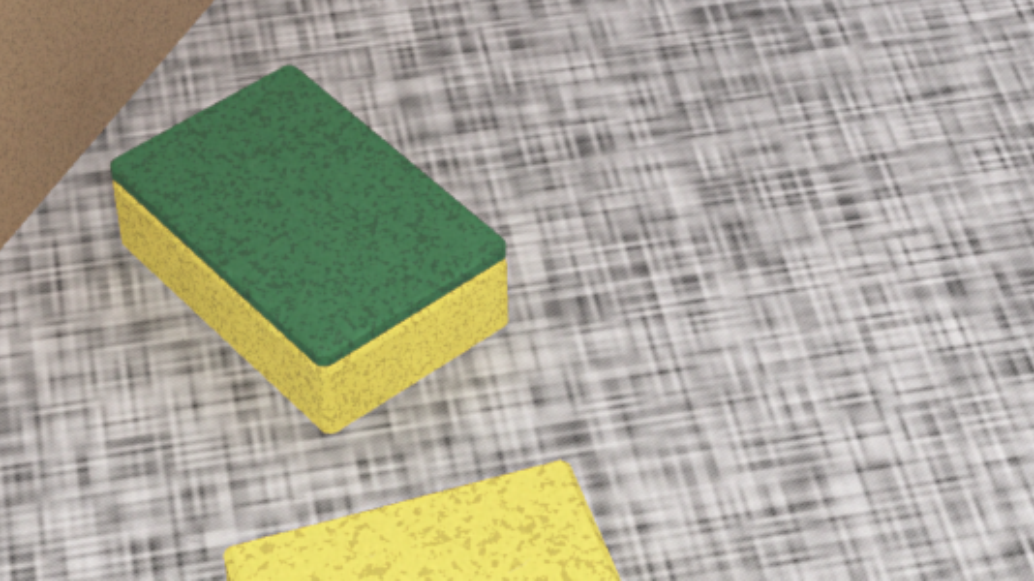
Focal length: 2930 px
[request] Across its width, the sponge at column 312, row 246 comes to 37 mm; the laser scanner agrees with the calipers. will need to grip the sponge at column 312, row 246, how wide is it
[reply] 37 mm
